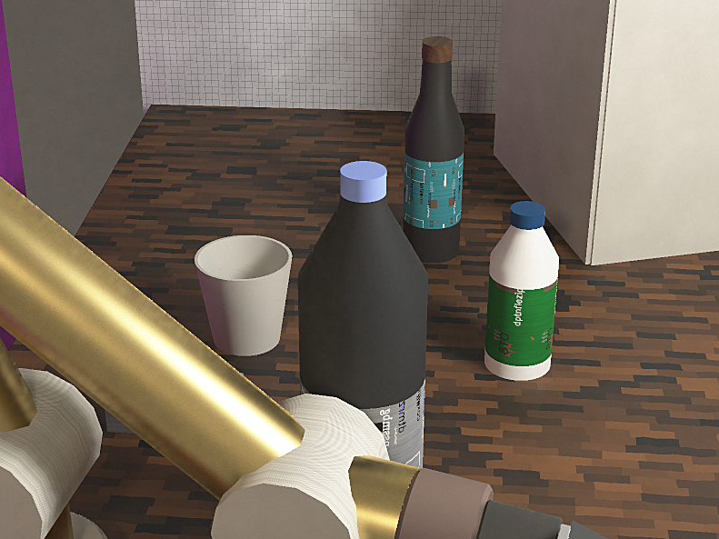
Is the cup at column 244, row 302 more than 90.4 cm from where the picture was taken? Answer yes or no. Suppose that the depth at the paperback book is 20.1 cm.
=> yes
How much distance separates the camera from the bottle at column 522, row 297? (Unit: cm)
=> 119.8 cm
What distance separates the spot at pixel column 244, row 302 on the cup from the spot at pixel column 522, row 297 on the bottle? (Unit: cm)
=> 24.7 cm
